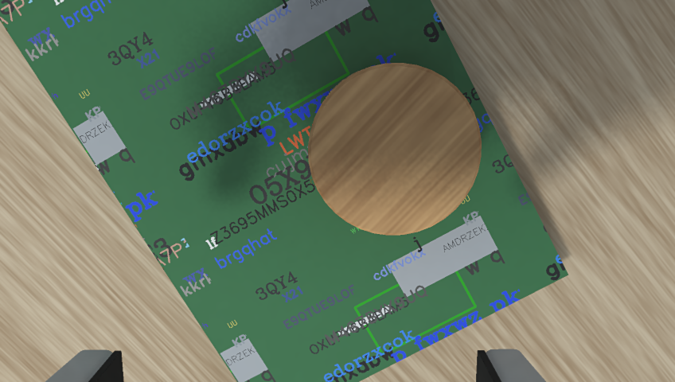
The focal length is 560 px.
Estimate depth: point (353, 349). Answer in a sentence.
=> Along the camera's viewing axis, point (353, 349) is 8.1 inches out.
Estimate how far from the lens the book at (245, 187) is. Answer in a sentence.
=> The camera depth at the book at (245, 187) is 7.6 inches.
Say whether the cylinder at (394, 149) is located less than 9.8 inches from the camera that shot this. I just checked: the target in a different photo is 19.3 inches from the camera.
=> yep
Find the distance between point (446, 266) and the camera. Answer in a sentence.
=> The distance from the camera to point (446, 266) is 7.9 inches.
